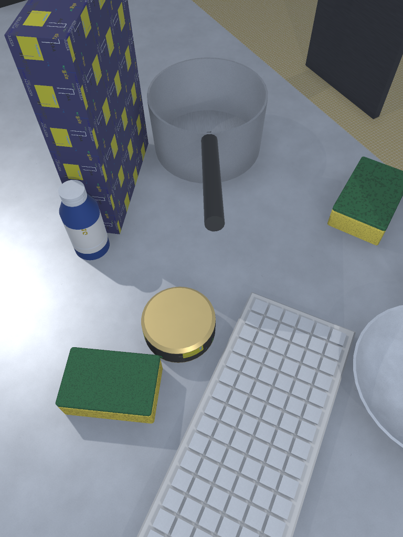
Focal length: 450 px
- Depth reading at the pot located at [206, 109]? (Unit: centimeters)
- Close to 75.6 centimeters.
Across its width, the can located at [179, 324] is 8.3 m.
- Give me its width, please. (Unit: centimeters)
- About 8.3 centimeters, going by the photo. Is 8.3 m a typo?
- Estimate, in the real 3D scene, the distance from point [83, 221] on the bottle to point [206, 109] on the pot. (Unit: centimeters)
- The distance is about 33.7 centimeters.
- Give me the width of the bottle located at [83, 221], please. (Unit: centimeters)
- 4.6 centimeters wide.
